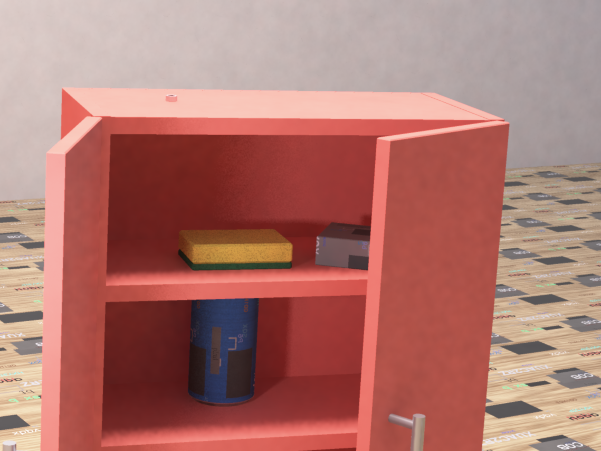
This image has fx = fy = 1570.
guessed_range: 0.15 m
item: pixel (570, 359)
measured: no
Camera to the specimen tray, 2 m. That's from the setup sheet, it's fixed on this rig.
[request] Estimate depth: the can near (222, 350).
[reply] 1.52 m
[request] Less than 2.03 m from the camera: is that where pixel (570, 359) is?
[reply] no
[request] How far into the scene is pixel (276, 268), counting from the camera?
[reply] 1.47 m
